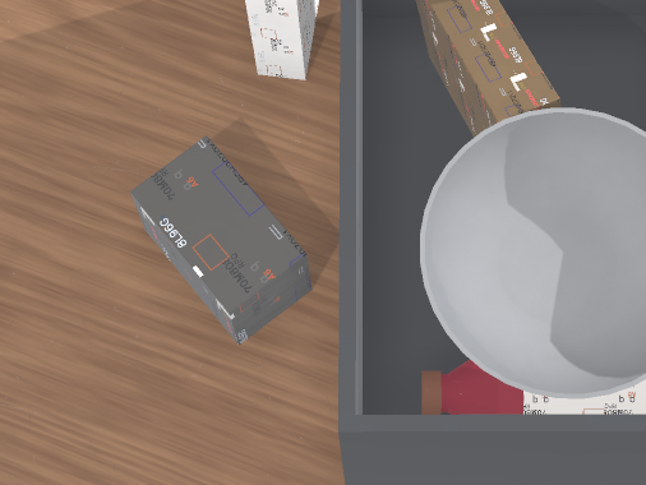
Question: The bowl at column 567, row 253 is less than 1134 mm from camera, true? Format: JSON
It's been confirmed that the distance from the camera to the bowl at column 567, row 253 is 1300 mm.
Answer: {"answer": false}

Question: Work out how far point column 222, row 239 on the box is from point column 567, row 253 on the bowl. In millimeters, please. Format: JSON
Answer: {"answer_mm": 285}

